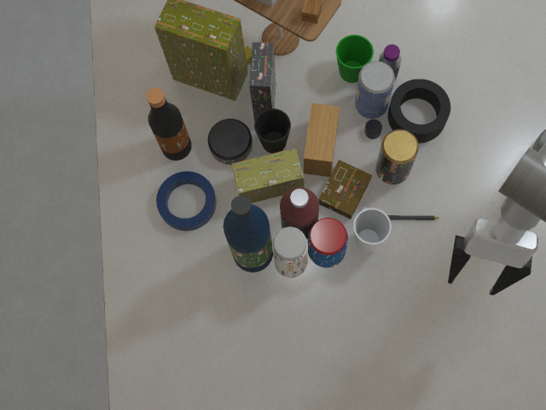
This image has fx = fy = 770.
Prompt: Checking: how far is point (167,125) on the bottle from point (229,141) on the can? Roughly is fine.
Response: 16 cm or so.

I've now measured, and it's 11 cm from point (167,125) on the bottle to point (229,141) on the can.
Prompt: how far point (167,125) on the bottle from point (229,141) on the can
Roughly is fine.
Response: I get 11 cm.

